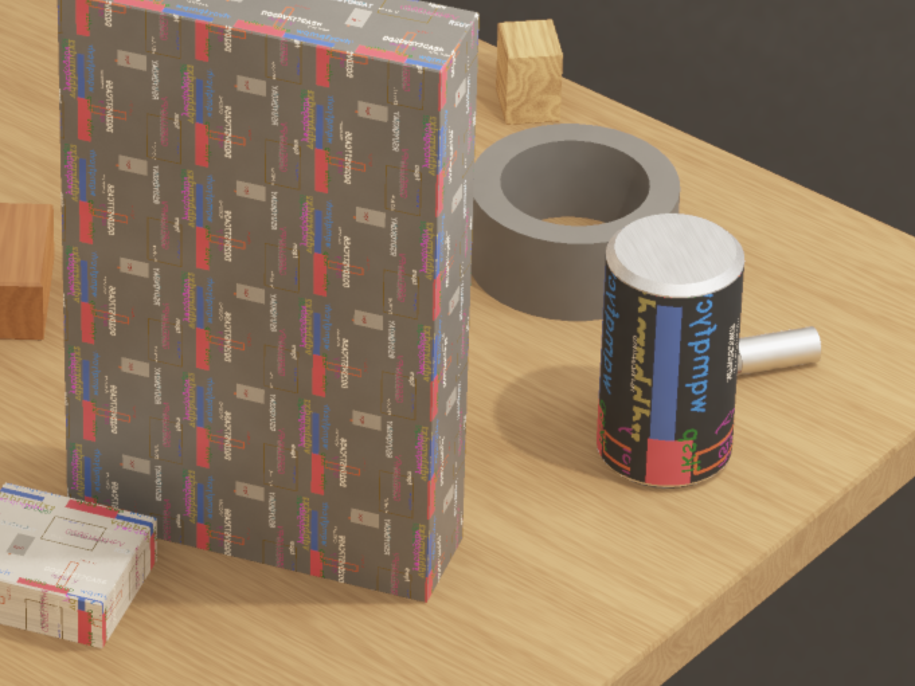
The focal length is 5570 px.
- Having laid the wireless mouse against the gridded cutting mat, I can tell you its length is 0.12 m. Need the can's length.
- 0.13 m.
